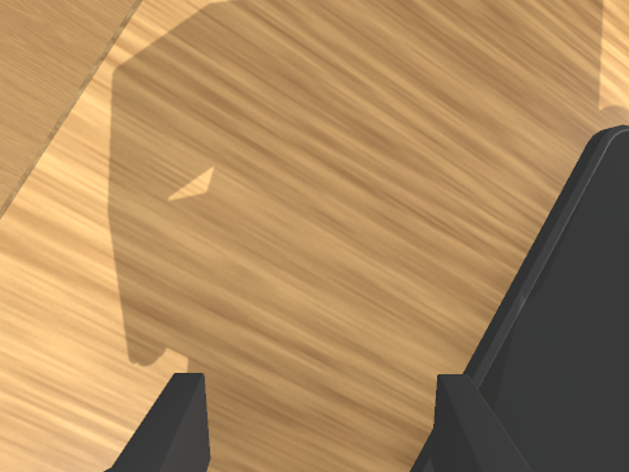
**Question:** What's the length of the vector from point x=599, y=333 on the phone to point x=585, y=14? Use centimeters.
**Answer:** approx 9.3 centimeters

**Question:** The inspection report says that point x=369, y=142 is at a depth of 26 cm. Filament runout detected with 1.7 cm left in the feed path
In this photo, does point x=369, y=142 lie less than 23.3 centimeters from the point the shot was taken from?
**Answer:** No

